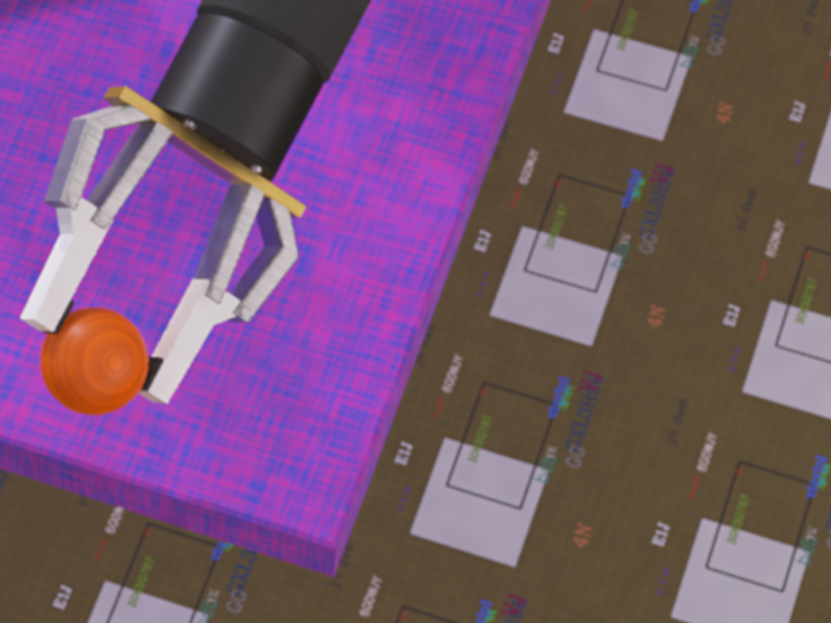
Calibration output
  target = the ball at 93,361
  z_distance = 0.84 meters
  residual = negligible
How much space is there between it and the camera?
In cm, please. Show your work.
Distance from the camera ≈ 84.0 cm (given)
Answer: 84.0 cm
